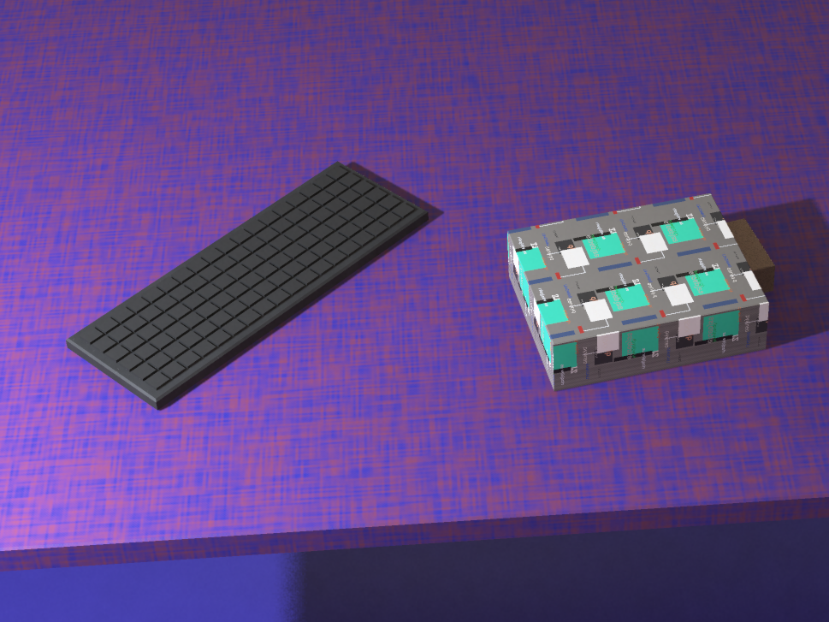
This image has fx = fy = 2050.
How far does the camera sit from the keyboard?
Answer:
About 198 centimeters.
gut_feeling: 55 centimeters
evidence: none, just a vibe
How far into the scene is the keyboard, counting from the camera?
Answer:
198 centimeters or so.
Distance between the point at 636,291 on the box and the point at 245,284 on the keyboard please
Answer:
roughly 38 centimeters
